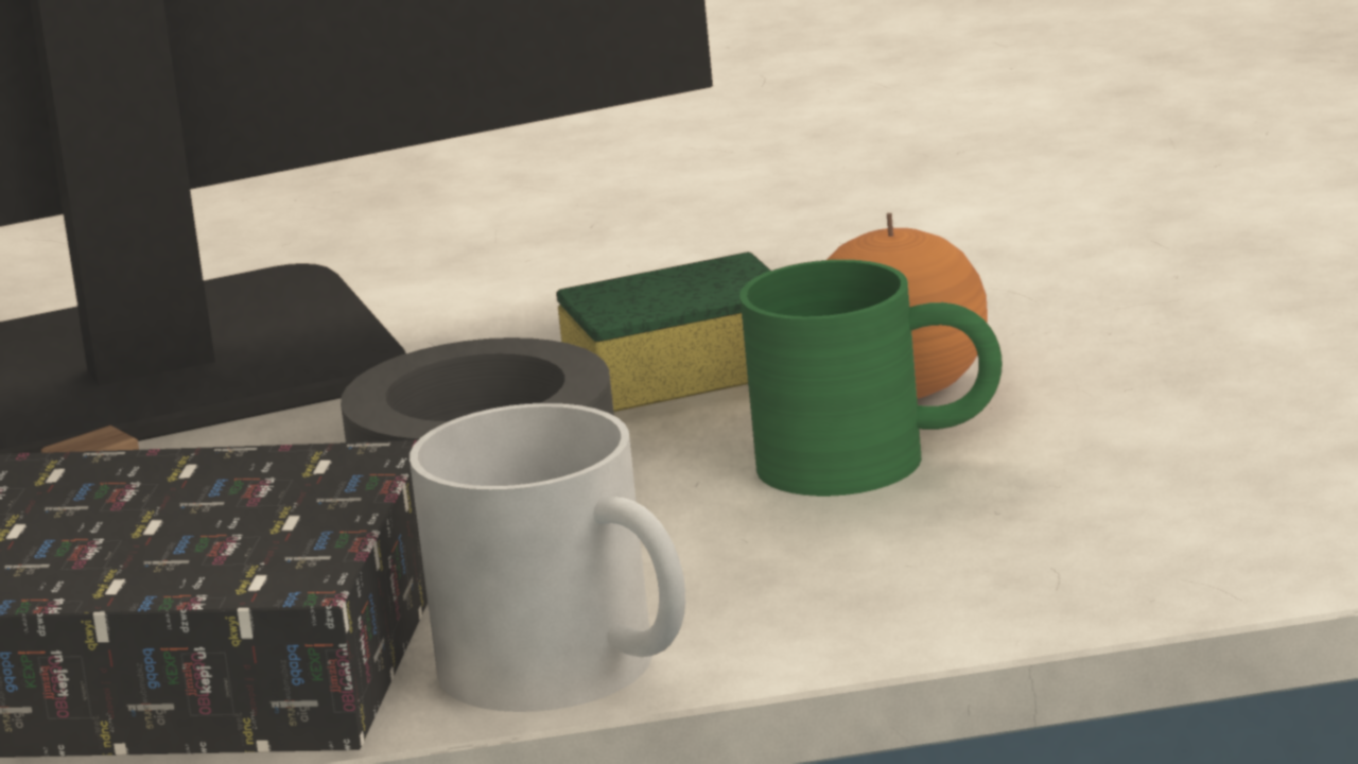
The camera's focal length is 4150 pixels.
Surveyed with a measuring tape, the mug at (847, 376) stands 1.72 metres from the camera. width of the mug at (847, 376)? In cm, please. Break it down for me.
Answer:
Distance = 172.0 cm (from the question)
Endpoints: (748, 385), (1001, 361)
Apparent size = √((1001 - 748)² + (385 - 361)²) = 254 px
Actual size = distance · apparent size / focal length = 172.0 · 254 / 4150 = 10.5 cm
